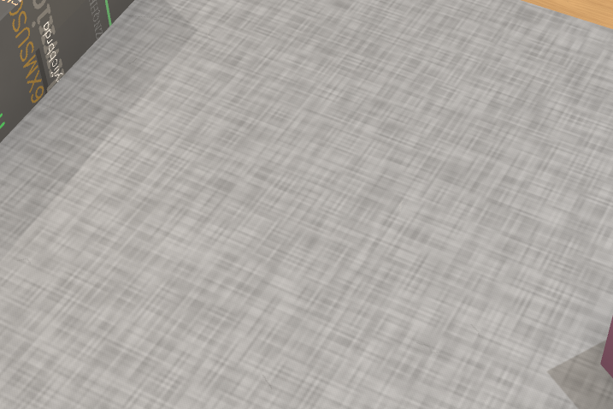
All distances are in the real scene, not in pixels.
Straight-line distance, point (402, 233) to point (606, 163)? ~10.3 cm.
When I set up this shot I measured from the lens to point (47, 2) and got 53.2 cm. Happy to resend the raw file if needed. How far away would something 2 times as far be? 106.4 cm.
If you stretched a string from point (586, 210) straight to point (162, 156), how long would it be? ~18.2 cm.
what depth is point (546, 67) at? ~56.1 cm.
